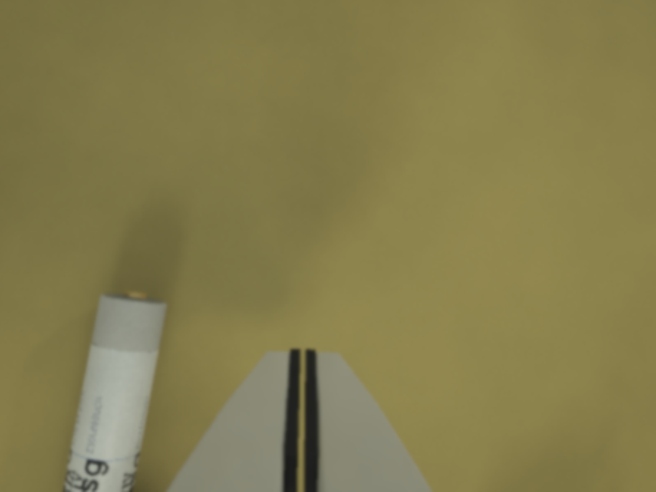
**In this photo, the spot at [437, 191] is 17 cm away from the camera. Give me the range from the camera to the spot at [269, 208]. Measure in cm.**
15.2

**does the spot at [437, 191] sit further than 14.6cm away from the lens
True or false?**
True

